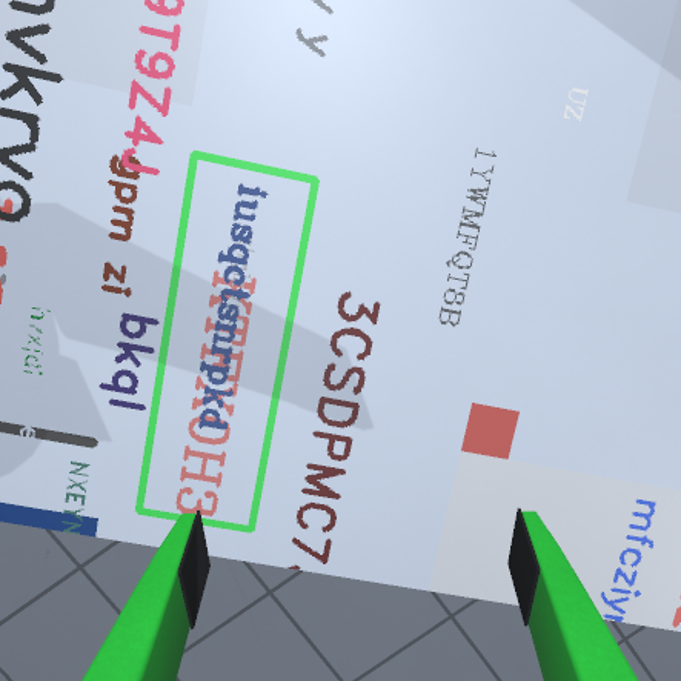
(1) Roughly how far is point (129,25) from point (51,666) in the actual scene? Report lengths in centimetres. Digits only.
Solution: 15.3
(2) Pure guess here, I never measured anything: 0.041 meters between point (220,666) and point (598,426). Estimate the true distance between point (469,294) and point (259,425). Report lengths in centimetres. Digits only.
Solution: 5.9
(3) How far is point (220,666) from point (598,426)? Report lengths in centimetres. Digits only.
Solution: 11.3
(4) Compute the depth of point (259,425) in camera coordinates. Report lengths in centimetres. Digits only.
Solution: 14
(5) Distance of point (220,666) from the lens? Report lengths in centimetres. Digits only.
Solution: 14.9
